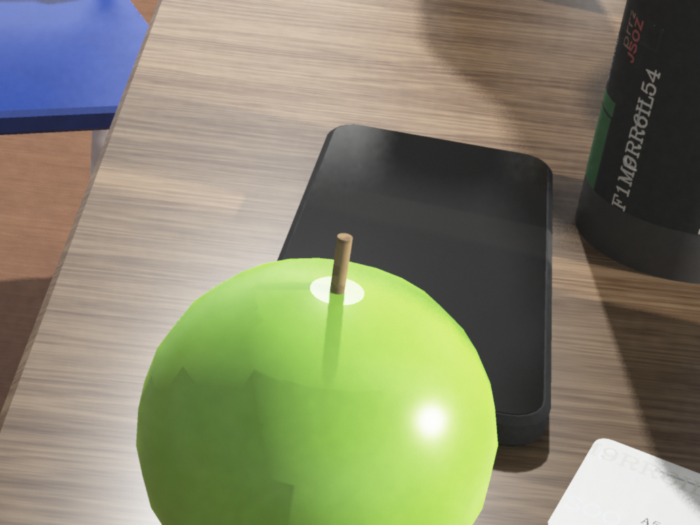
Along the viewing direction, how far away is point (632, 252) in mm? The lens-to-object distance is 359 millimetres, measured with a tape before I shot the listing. 359 millimetres
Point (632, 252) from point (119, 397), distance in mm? 154 millimetres
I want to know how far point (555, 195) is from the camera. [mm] 395 millimetres
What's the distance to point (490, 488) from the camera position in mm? 268 millimetres
